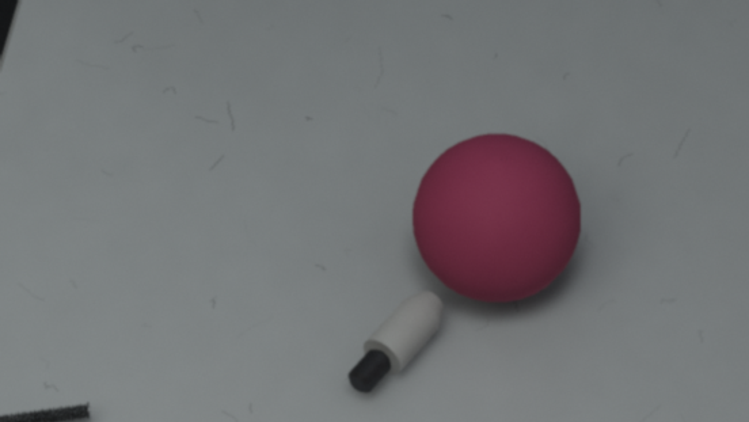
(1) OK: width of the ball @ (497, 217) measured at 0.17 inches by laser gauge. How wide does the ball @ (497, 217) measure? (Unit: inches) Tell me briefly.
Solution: It looks closer to 2.2 inches, so I'd double-check that 0.17 inches.
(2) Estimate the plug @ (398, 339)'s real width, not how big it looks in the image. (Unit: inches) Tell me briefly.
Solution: roughly 0.6 inches
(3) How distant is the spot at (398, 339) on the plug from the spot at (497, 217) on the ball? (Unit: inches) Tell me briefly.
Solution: Around 2.1 inches, point to point.
